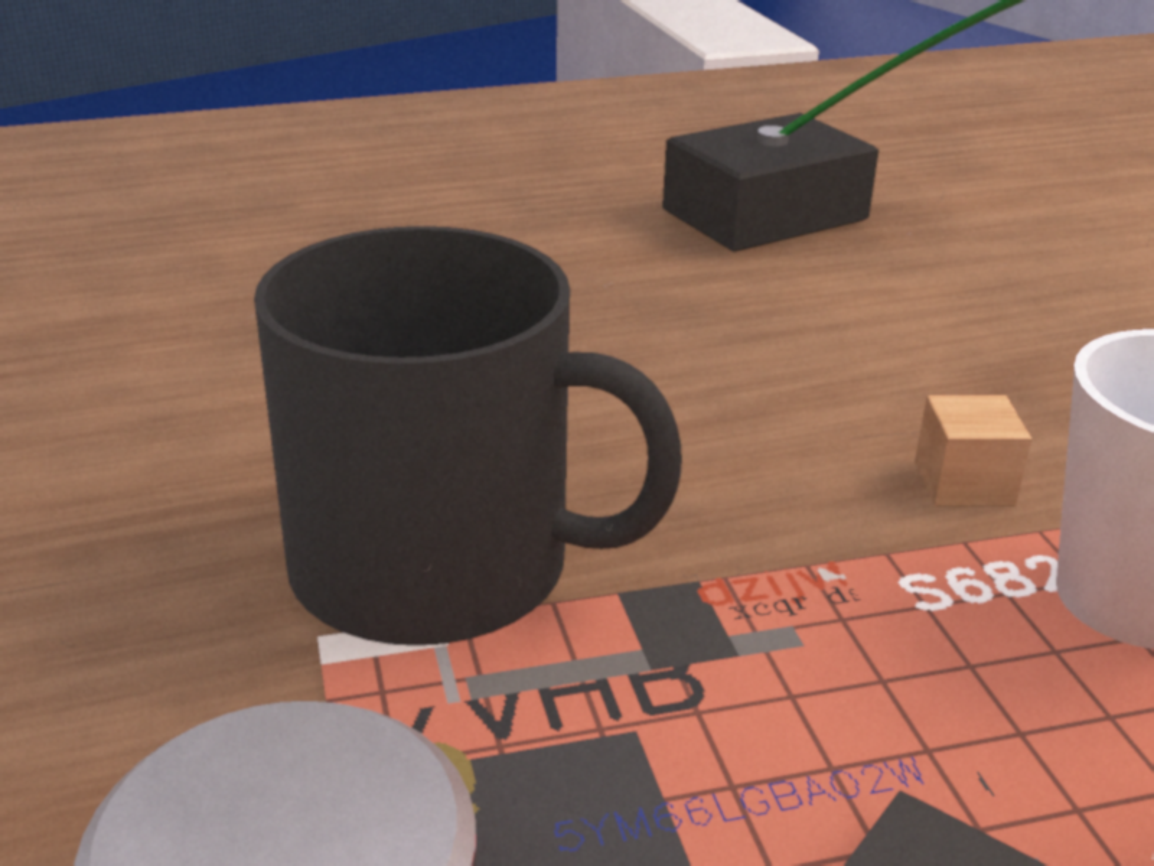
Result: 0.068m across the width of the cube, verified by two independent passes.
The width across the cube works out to 0.068m.
